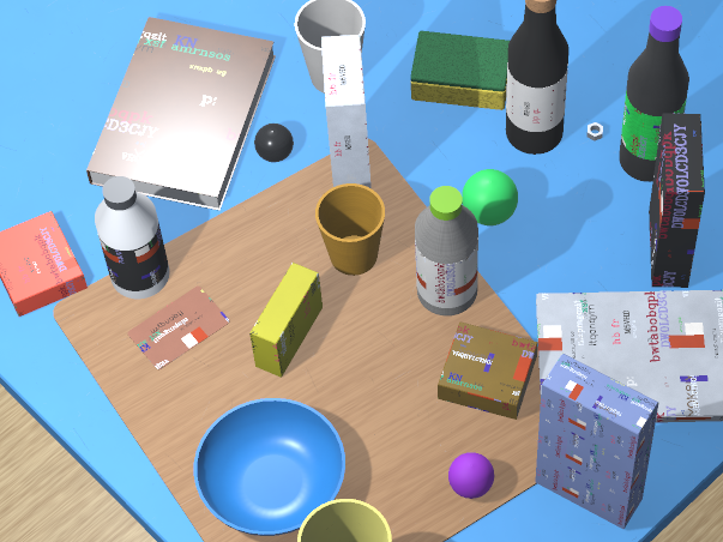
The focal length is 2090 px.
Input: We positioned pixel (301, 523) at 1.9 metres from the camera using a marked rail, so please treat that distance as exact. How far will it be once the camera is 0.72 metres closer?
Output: Going by the figure you gave, it's 1.18 metres.
